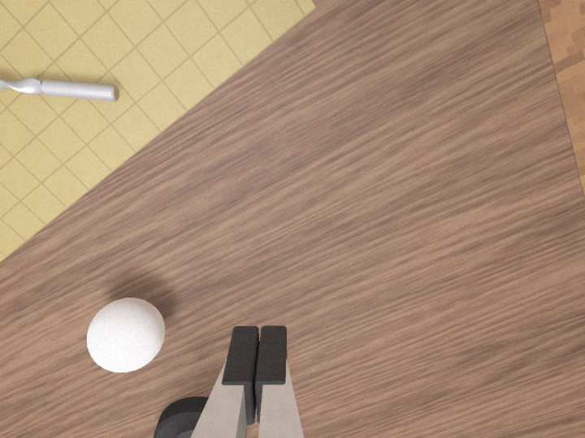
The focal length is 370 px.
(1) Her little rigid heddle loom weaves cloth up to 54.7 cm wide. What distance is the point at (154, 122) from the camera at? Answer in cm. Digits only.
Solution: 25.6
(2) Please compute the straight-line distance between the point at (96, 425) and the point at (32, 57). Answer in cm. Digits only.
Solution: 34.9
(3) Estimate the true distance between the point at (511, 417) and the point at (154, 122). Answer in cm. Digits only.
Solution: 43
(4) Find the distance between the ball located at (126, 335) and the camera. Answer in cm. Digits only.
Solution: 27.1
